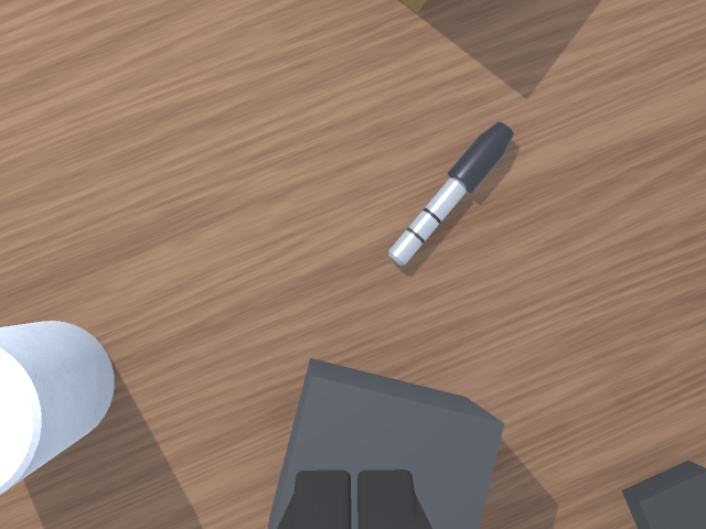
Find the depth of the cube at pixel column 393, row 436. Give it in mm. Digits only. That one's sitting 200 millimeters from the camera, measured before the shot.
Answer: 200
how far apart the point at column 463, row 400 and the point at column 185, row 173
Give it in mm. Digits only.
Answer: 104
